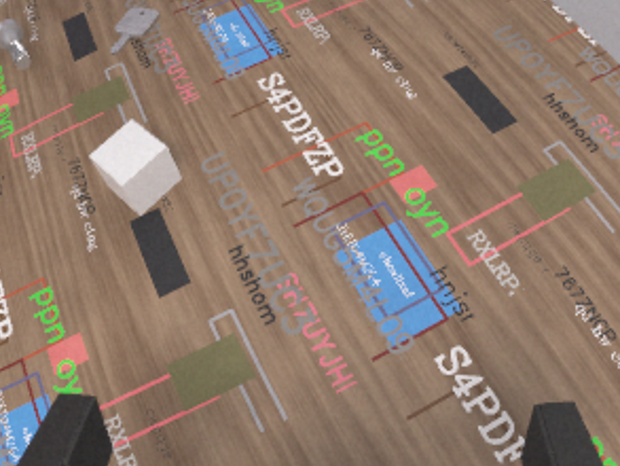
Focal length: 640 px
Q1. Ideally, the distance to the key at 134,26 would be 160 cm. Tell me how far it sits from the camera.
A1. 43.7 cm.

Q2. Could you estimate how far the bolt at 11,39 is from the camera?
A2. 43 cm.

